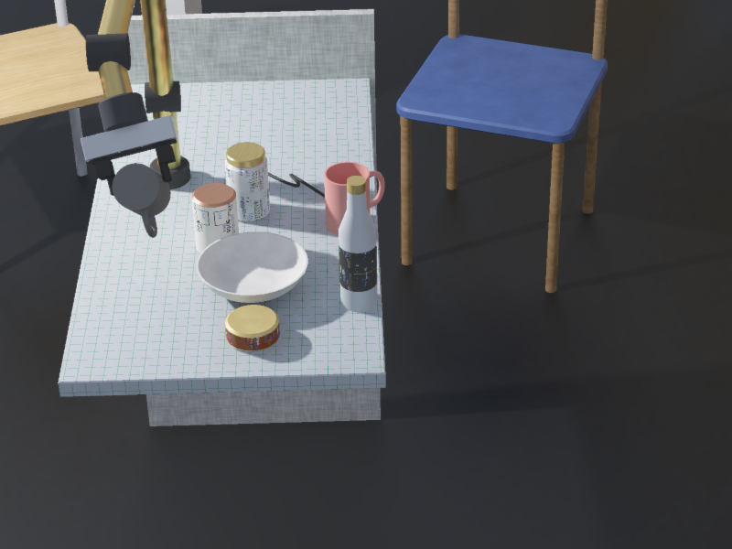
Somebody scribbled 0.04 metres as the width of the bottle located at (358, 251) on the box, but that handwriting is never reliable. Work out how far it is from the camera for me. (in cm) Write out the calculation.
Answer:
True size ≈ 5.9 cm
Opposite edges: (338, 244), (376, 243)
Apparent size = √((376 - 338)² + (244 - 243)²) = 38 px
Focal length ≈ 1740 px
Depth = focal length · true size / apparent size = 1740 · 5.9 / 38 = 270.2 cm
